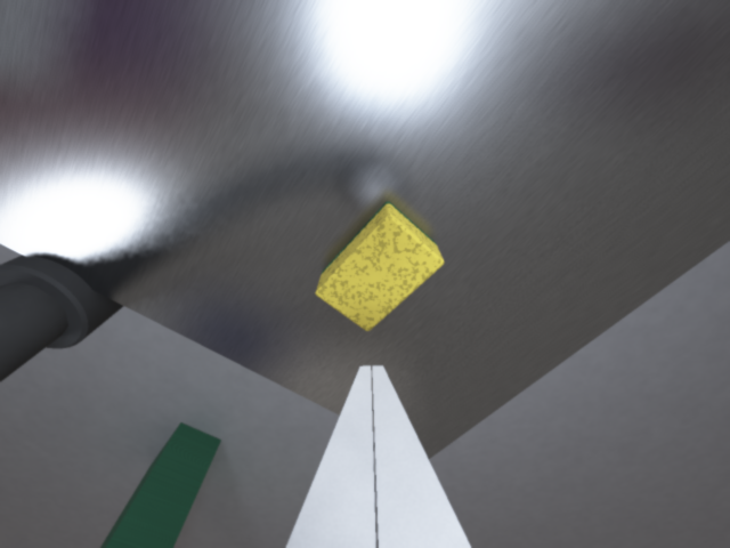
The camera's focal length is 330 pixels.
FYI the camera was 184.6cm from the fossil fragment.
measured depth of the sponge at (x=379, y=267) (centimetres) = 24.2
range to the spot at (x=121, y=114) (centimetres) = 23.2
